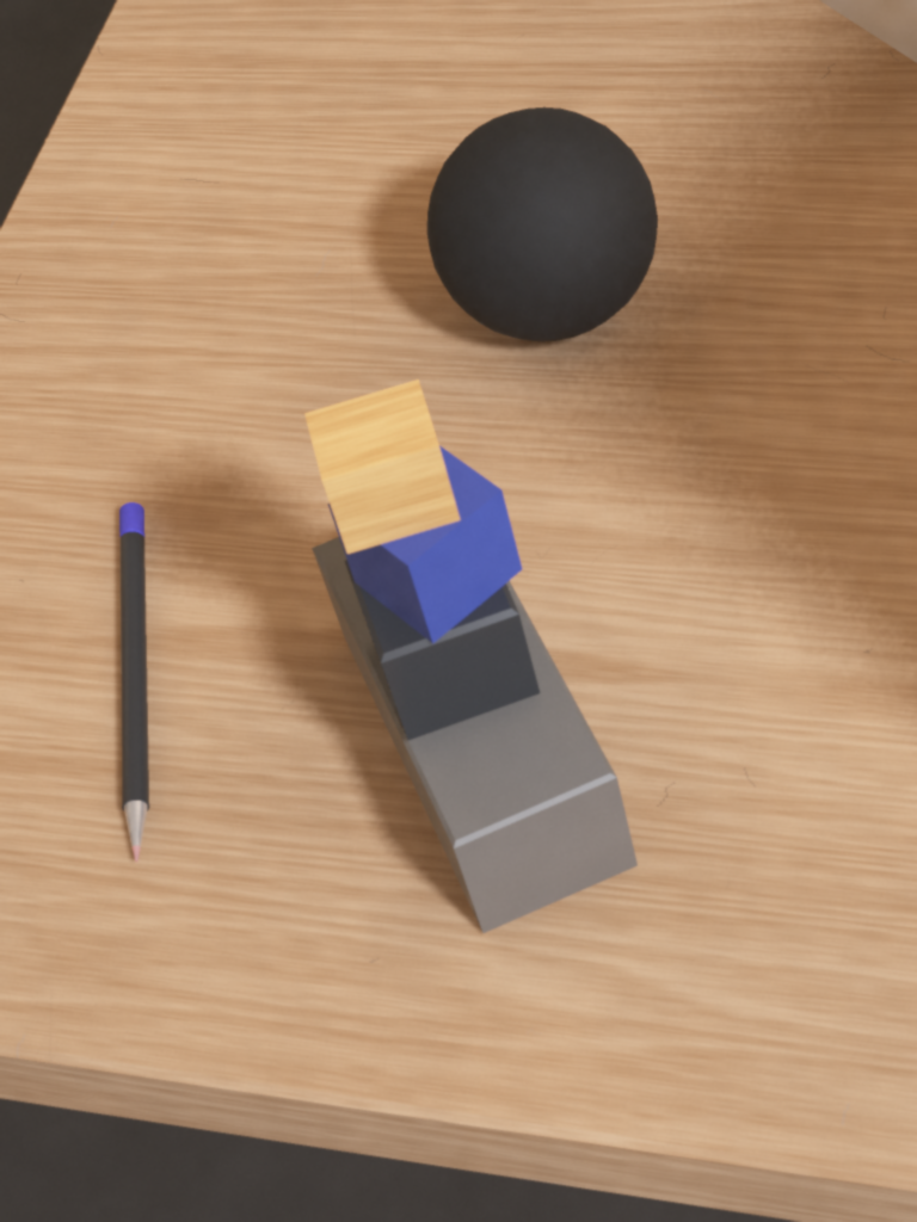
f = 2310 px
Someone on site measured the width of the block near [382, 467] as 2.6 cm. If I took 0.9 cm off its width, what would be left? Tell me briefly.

It works out to 1.7 cm.

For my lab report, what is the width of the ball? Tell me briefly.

For the ball, the width is 6.6 cm.

